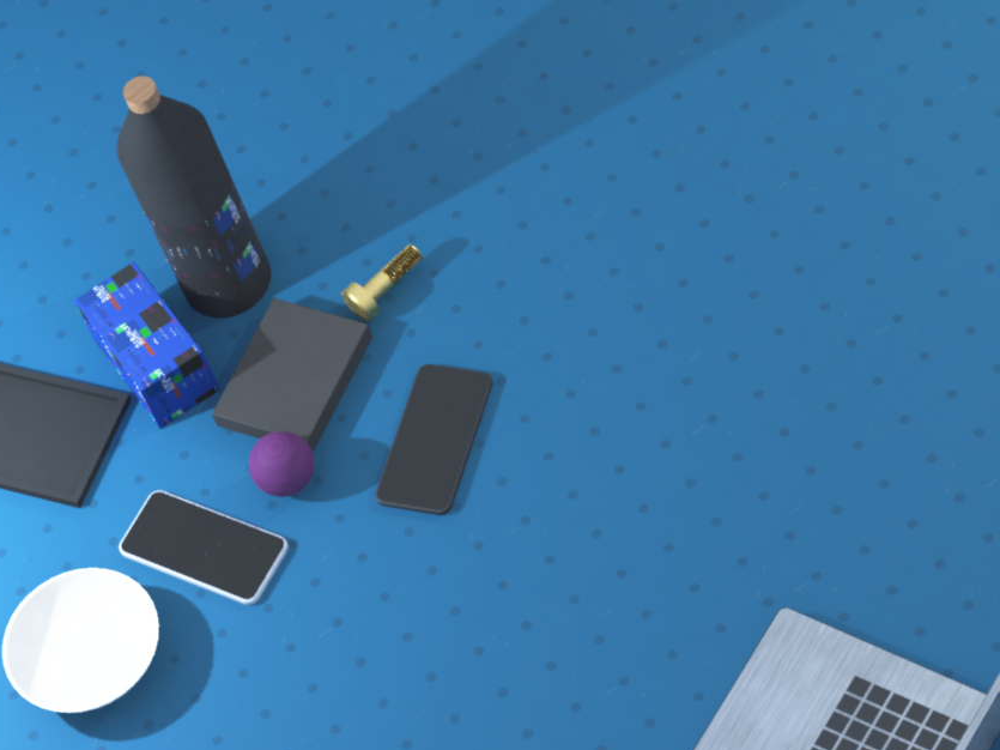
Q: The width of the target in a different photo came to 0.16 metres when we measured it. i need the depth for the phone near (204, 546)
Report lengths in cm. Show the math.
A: Actual size ≈ 7.2 cm
Edge pixels: (190, 581), (217, 512)
Size in the image = sqrt((217 - 190)^2 + (581 - 512)^2) = 74 px
Focal length ≈ 3680 px
Distance = focal length * actual size / size in the image = 3680 * 7.2 / 74 = 358.1 cm
